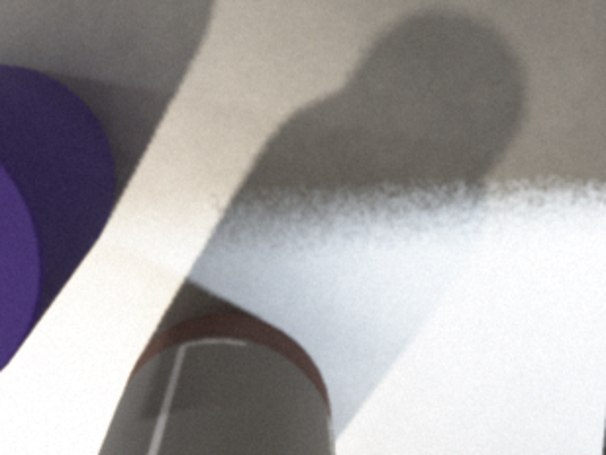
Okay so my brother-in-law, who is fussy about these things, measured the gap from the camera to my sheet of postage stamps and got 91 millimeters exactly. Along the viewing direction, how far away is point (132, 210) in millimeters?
about 221 millimeters
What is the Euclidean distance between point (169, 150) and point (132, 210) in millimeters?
about 15 millimeters
